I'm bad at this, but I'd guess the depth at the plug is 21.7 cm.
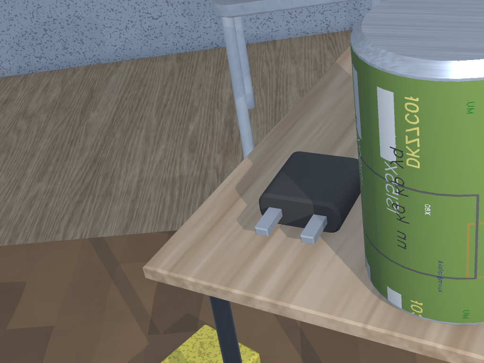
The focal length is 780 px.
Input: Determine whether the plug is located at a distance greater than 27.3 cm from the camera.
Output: Yes.
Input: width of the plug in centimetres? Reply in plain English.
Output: About 4.1 cm.
